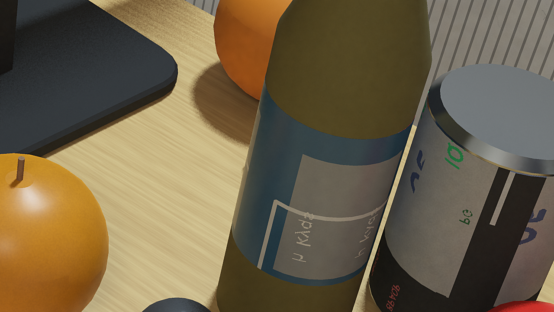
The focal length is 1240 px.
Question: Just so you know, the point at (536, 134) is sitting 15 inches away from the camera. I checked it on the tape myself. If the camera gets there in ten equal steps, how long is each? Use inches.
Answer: 1.5 inches

